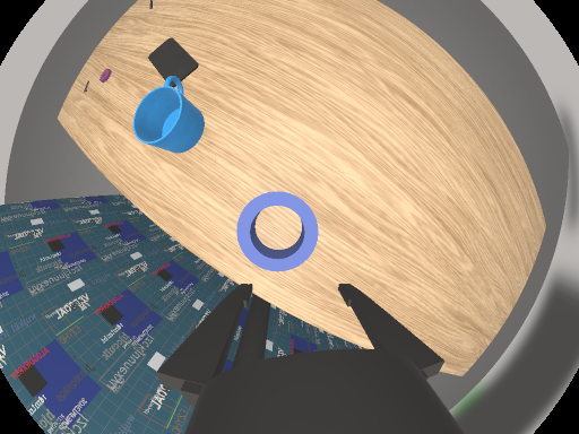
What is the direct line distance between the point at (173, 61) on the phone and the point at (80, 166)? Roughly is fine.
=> 163 cm
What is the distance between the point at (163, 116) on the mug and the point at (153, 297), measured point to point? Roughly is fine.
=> 53 cm
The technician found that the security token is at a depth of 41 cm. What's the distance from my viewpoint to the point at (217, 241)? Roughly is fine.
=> 33 cm
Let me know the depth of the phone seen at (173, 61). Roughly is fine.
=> 28 cm
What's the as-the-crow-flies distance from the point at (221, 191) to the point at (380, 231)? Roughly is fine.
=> 28 cm
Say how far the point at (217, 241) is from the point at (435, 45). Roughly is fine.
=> 68 cm
